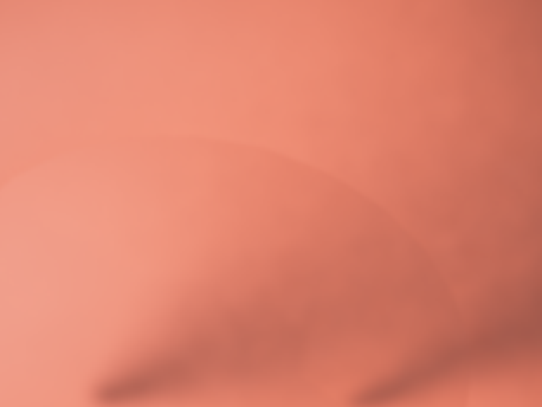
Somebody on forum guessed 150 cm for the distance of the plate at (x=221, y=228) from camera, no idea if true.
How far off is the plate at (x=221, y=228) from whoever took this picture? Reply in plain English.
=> 8.7 cm from the camera.
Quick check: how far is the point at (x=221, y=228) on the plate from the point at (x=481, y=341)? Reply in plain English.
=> Looks like 6.7 cm.
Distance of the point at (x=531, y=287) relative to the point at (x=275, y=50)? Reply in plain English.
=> 7.3 cm
